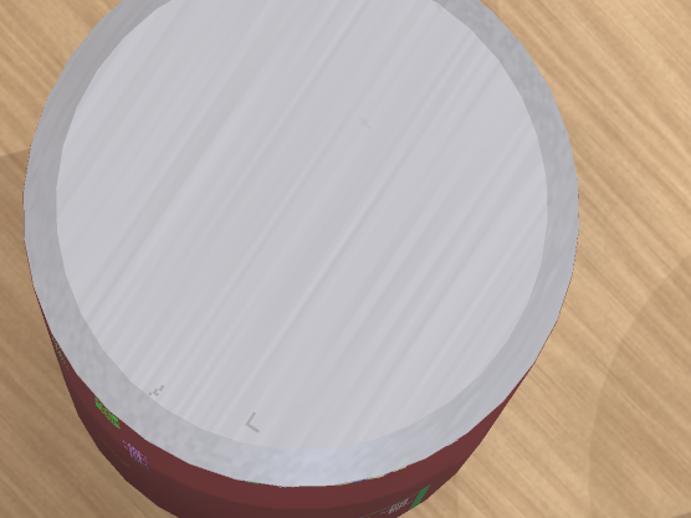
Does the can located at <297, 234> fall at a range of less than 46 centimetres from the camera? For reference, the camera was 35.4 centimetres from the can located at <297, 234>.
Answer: yes
